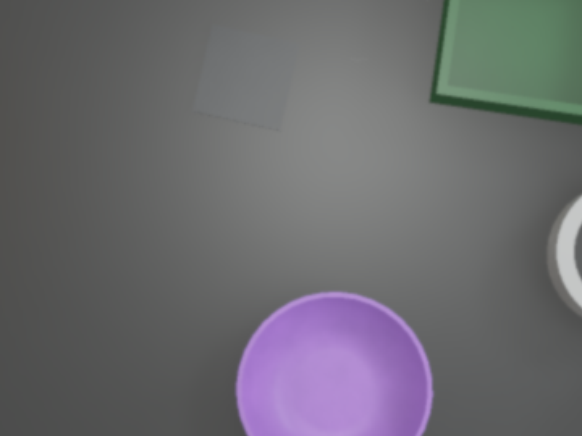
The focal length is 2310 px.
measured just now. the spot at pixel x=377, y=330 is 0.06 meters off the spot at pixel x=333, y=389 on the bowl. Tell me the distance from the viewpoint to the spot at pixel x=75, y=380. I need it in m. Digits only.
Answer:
1.85
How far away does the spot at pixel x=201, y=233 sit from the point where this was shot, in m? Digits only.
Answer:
1.86
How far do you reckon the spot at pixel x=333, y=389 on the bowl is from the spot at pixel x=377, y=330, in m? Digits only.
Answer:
0.06
